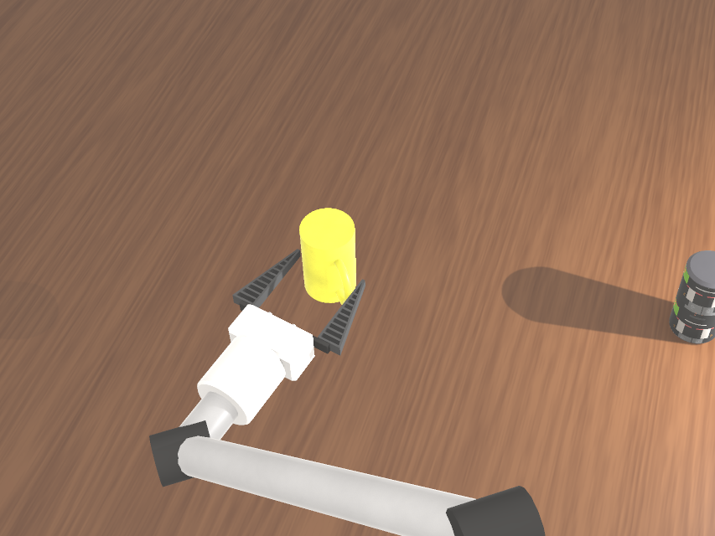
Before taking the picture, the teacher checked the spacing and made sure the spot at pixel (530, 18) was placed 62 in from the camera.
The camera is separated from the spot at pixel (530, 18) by 62 in.
